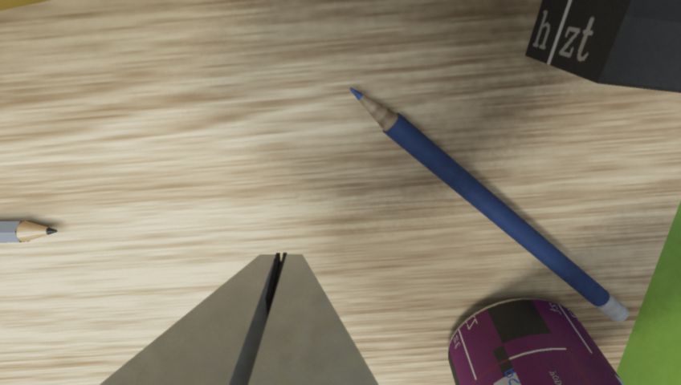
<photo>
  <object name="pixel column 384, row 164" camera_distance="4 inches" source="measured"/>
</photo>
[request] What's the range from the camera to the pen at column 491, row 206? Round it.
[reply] About 4 inches
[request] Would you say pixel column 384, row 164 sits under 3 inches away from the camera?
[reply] No
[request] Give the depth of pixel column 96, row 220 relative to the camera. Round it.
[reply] About 4 inches
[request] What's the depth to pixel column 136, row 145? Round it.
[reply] About 4 inches
